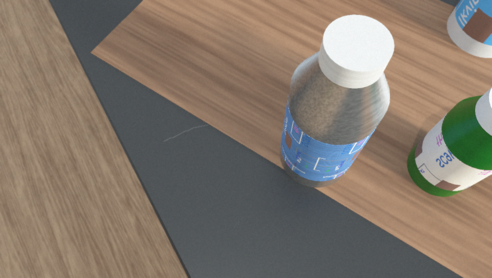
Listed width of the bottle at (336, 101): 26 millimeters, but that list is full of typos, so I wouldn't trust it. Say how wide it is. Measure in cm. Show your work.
Distance from the camera ≈ 19.2 cm
Edge pixels: (294, 72), (376, 127)
Apparent size = √((376 - 294)² + (127 - 72)²) = 99 px
Focal length ≈ 380 px
Physical size = distance from the camera × apparent size / focal length = 19.2 × 99 / 380 = 5.0 cm
